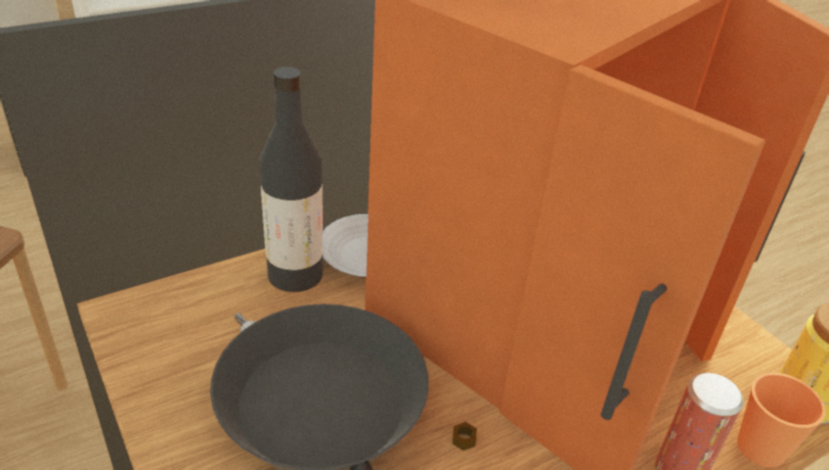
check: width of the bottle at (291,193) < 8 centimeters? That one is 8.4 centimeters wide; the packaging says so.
no
